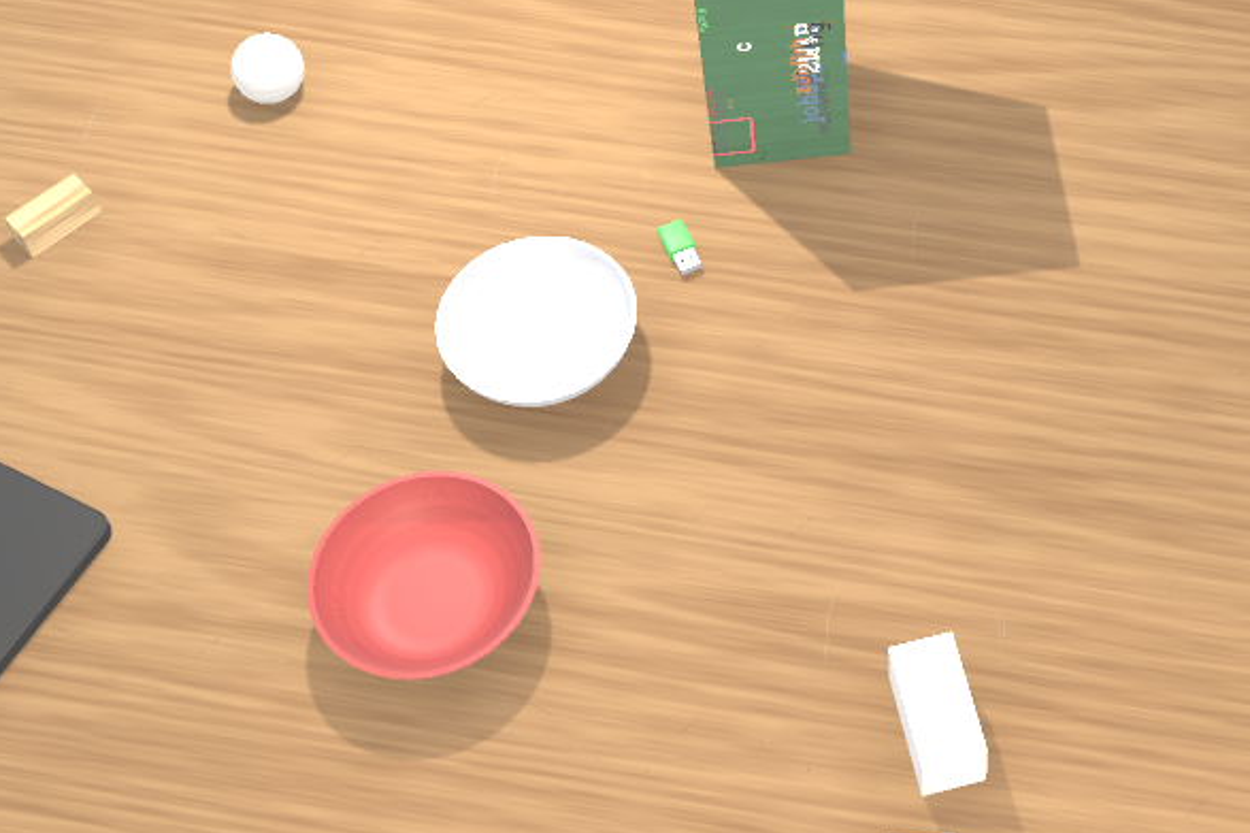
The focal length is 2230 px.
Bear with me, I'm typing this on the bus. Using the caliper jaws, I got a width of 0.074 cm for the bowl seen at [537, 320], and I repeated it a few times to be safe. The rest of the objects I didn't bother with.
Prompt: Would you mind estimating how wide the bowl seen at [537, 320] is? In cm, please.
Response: 0.074 cm can't be right. It looks like about 10.2 cm.

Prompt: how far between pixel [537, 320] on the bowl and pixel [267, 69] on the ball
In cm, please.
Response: Close to 22.2 cm.

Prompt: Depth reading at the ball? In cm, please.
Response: I'd say 124.7 cm.

